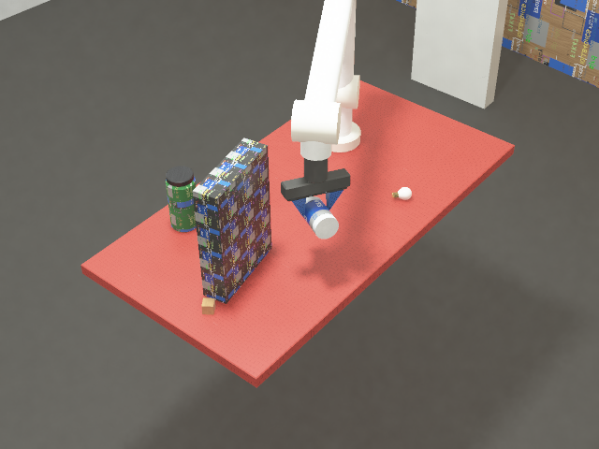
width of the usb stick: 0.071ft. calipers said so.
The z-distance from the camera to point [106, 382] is 10ft.
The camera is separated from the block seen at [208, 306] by 7ft.
